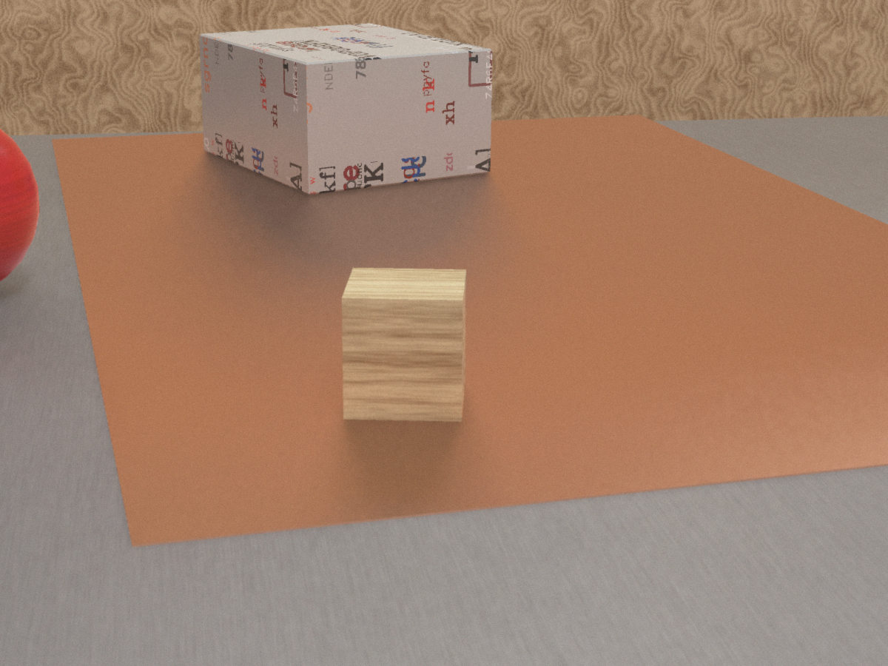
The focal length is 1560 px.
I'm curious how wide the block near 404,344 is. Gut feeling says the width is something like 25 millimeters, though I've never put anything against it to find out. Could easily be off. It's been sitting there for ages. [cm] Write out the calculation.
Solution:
Distance from the camera ≈ 40.1 cm
Opposite edges: (343, 343), (465, 345)
Apparent size = √((465 - 343)² + (345 - 343)²) = 122 px
Physical size = distance from the camera · apparent size / focal length = 40.1 · 122 / 1560 = 3.1 cm
